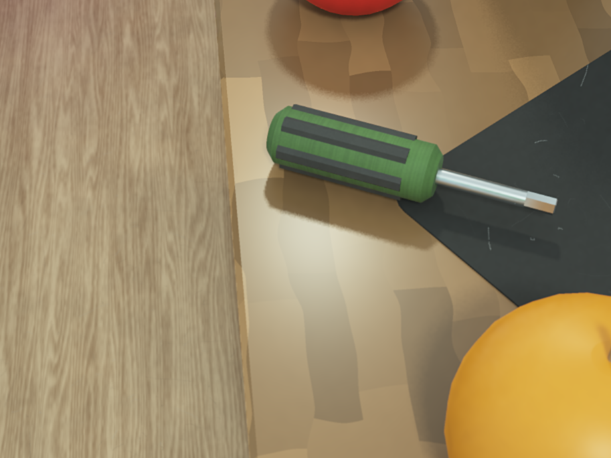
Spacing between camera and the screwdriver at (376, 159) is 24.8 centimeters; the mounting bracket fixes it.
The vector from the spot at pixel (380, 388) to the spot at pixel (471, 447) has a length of 4.6 centimeters.
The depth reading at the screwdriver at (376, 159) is 24.8 centimeters.
